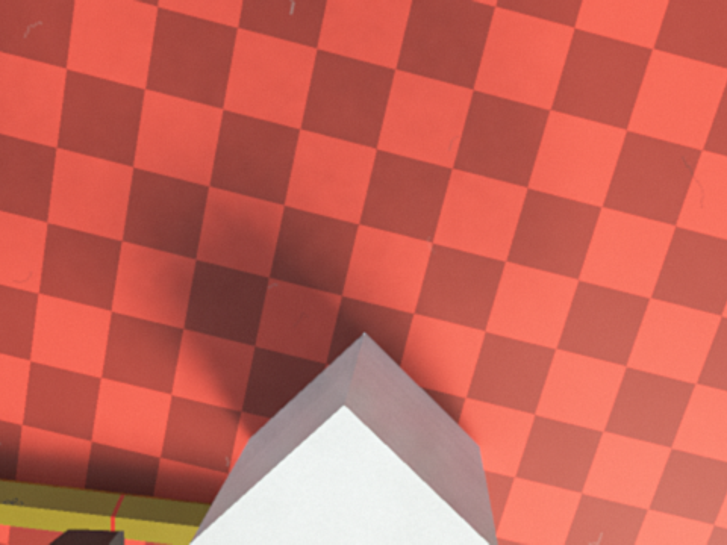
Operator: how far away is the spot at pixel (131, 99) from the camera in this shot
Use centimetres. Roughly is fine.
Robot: 14
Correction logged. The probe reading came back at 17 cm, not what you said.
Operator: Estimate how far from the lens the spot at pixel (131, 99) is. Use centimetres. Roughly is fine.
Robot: 17
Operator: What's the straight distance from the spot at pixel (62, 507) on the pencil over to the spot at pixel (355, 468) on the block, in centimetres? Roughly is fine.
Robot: 10
